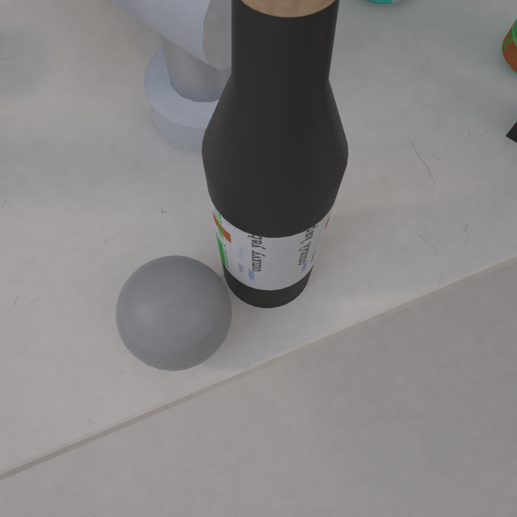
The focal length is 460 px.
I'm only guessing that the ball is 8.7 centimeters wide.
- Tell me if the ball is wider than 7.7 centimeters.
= no
